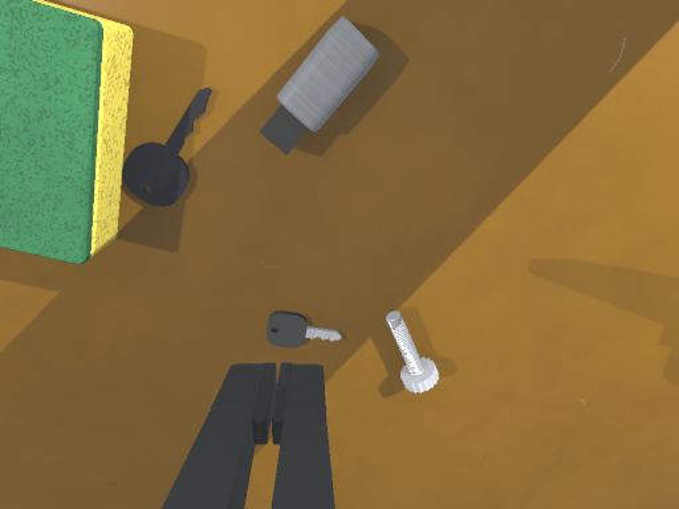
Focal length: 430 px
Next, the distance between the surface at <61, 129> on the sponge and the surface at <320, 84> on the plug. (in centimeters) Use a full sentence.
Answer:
The distance from the surface at <61, 129> on the sponge to the surface at <320, 84> on the plug is 9.4 cm.
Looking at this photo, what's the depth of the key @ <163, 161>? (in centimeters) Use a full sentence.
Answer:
Measured from the camera, the key @ <163, 161> is 18.5 cm away.
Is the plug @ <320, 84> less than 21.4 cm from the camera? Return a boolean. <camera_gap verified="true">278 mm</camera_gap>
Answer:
False
